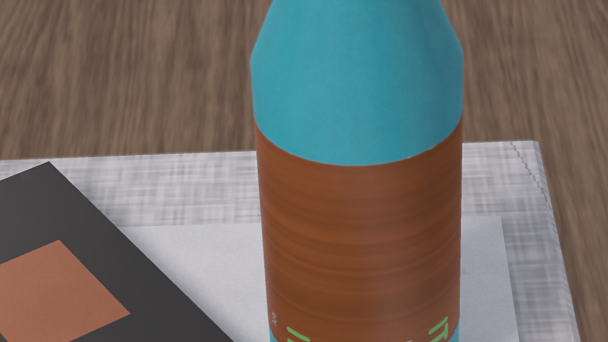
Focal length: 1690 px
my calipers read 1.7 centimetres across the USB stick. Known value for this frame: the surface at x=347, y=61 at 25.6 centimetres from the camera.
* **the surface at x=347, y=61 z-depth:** 25.6 centimetres
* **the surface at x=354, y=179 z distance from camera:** 26.5 centimetres
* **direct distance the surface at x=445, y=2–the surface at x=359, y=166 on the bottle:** 131.2 centimetres
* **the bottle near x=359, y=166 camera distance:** 26.3 centimetres
